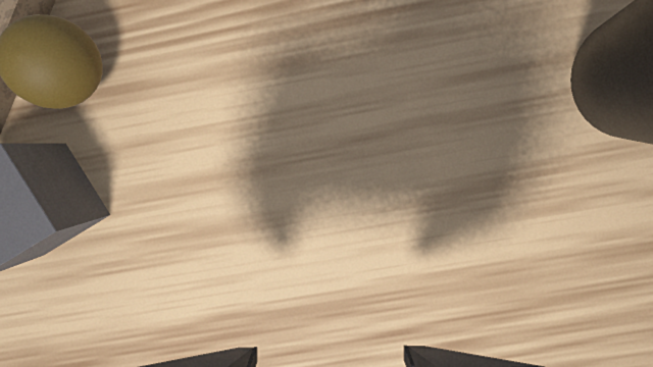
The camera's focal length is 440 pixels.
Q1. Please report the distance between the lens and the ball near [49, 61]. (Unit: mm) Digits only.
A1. 175

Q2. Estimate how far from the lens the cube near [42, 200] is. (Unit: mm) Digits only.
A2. 179

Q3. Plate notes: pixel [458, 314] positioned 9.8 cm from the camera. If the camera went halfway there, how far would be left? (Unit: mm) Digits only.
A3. 49

